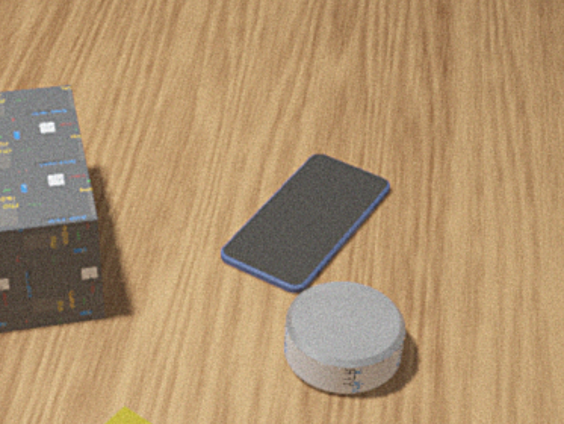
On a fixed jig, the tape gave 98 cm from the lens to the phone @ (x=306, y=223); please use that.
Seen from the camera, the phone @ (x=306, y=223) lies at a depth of 98 cm.
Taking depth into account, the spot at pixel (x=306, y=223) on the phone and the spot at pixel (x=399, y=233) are 7.6 cm apart.
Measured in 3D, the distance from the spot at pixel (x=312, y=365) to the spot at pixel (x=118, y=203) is 24.8 cm.
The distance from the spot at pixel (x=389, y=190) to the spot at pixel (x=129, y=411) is 31.3 cm.
